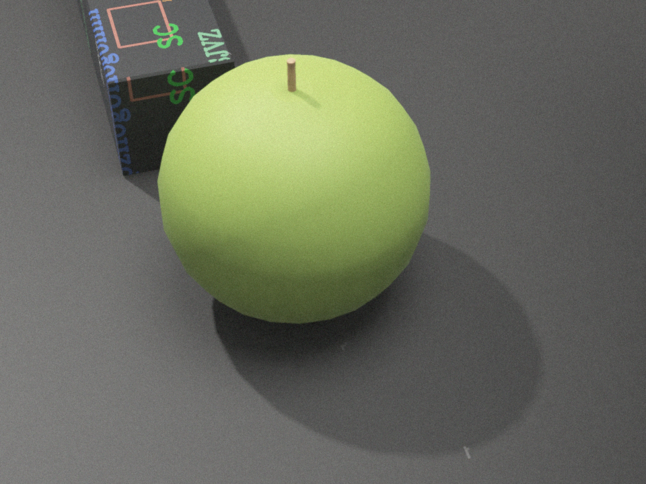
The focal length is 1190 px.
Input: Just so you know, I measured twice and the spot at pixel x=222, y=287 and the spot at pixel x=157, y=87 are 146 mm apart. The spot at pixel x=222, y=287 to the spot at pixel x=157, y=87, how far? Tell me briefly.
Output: 146 mm, as you mentioned.
